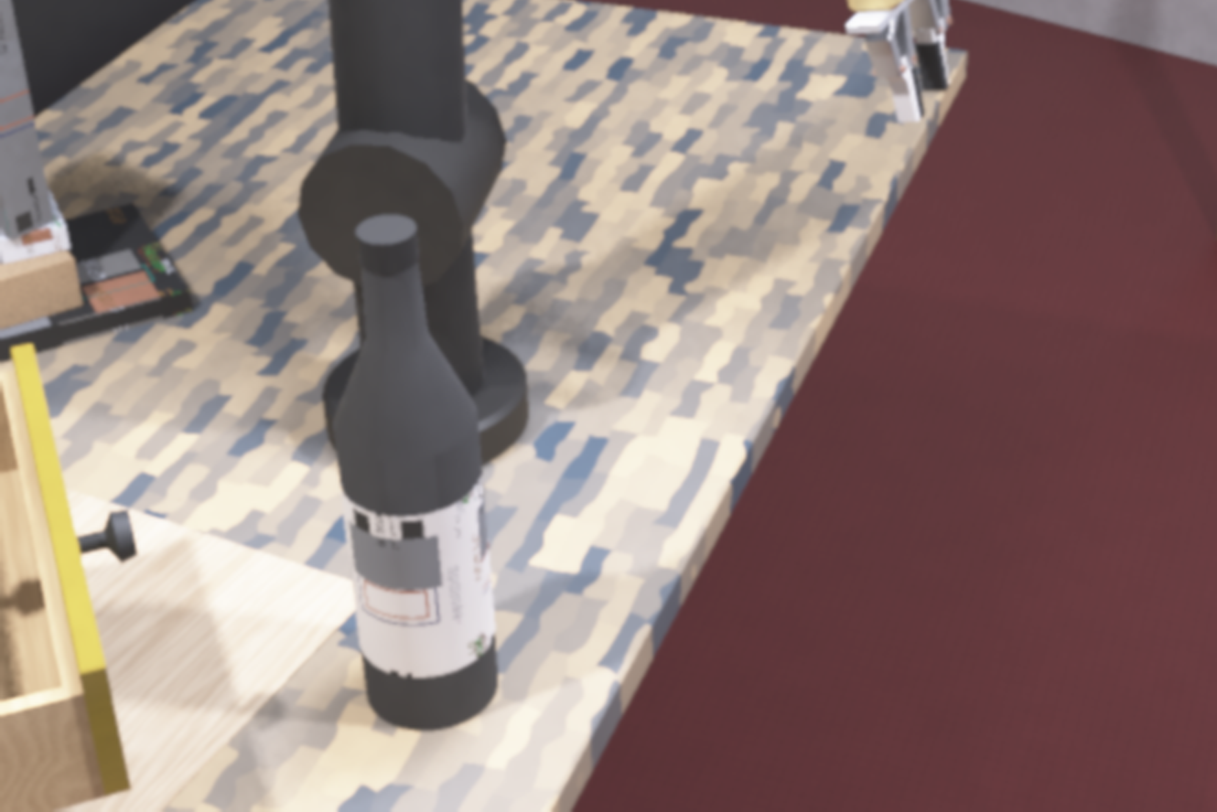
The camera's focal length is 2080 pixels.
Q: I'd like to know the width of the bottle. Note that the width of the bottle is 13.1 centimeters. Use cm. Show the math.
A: Physical span ≈ 13.1 cm (your figure)
So the width is 13.1 cm.
